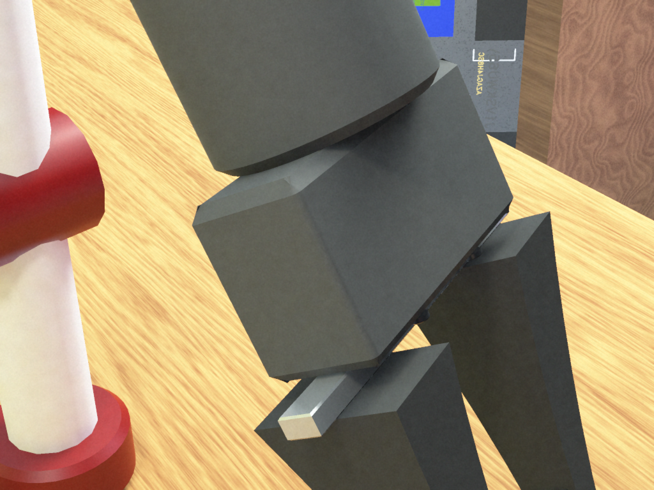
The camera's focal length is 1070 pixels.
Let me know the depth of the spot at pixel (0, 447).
~536 mm
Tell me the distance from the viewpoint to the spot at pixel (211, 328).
~679 mm
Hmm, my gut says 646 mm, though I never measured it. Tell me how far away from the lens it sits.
~679 mm
